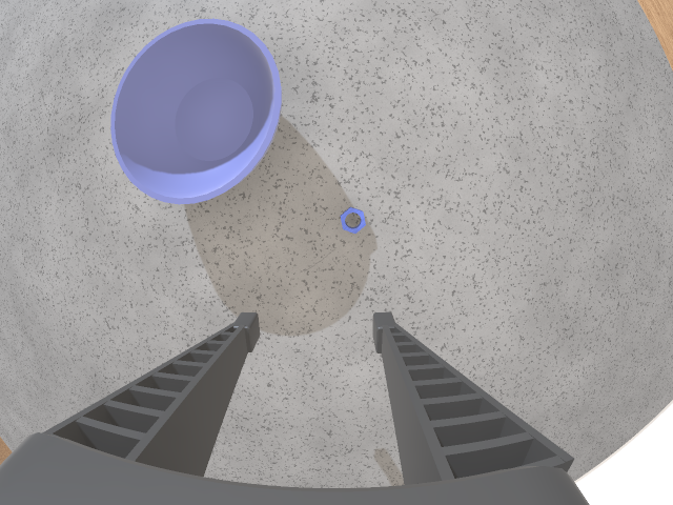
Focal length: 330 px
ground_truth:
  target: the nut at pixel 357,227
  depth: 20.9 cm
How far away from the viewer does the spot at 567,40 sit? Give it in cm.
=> 18
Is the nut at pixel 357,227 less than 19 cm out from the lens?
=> No.
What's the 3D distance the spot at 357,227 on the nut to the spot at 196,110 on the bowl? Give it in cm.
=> 13.7
